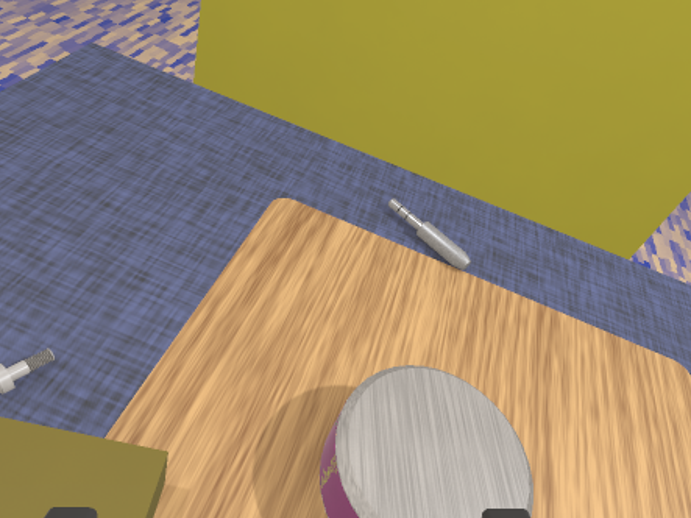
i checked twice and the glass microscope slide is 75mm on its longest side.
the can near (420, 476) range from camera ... 211mm
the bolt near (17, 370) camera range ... 225mm
